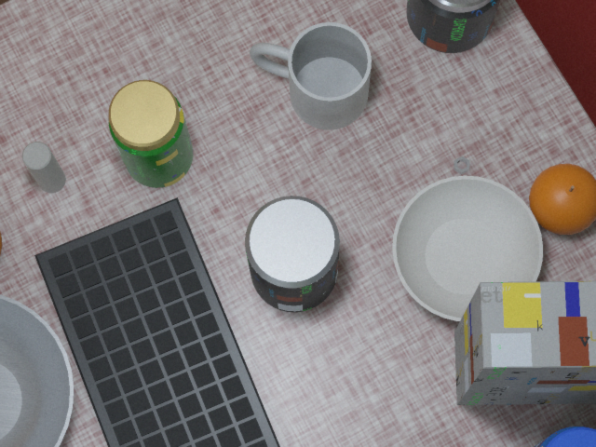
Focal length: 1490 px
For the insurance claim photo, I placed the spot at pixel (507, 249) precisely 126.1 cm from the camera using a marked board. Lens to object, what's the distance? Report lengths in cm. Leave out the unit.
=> 126.1
